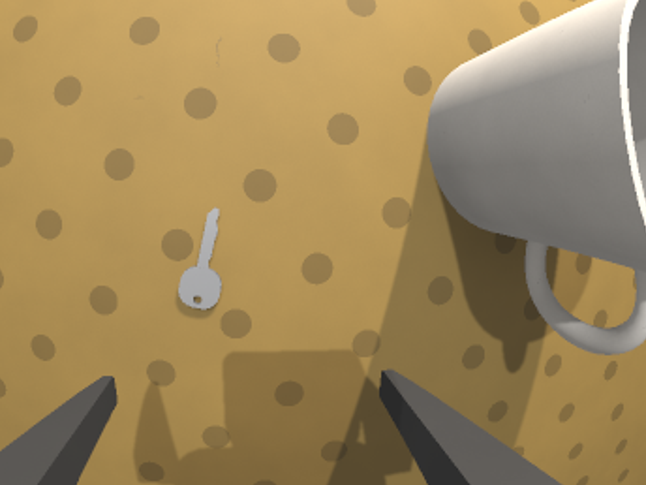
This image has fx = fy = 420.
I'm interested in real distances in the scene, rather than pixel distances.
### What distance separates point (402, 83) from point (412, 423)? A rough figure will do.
As the crow flies, point (402, 83) to point (412, 423) is 6 inches.

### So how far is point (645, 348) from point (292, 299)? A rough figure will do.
The straight-line distance between point (645, 348) and point (292, 299) is 10 inches.

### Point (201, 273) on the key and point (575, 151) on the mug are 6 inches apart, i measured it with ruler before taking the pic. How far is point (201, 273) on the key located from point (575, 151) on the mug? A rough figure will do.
Point (201, 273) on the key and point (575, 151) on the mug are 6 inches apart.

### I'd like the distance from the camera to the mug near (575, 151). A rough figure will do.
The z-distance from the camera to the mug near (575, 151) is 4 inches.

